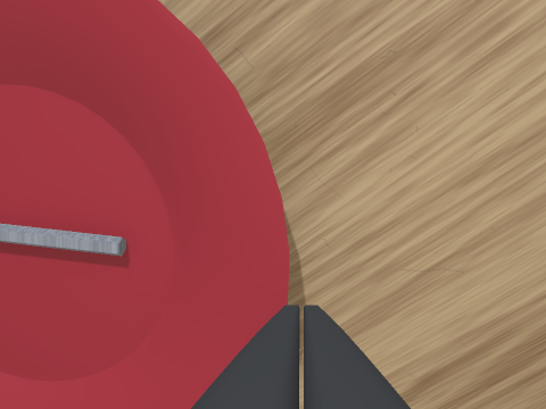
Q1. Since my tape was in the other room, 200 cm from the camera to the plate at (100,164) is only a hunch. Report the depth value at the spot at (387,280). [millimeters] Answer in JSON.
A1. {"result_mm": 127}

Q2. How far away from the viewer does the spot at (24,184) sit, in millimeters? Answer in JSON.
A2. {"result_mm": 135}

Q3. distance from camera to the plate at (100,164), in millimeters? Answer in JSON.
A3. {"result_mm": 130}

